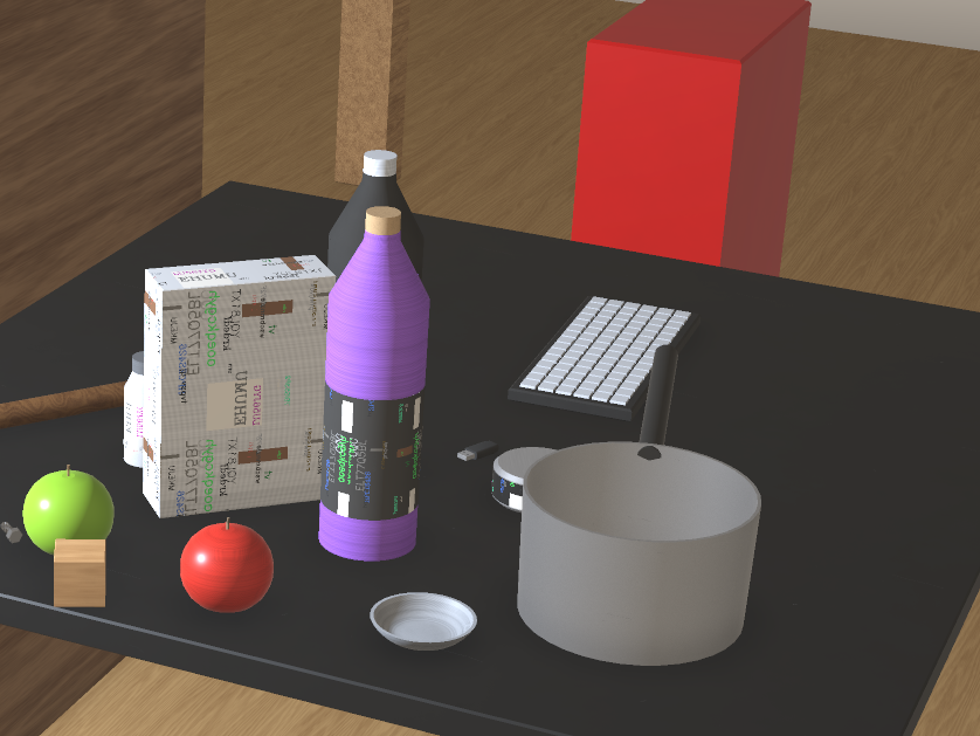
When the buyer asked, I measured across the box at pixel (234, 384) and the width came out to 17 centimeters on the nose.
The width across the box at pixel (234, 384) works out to 17 centimeters.
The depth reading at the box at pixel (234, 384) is 237 centimeters.
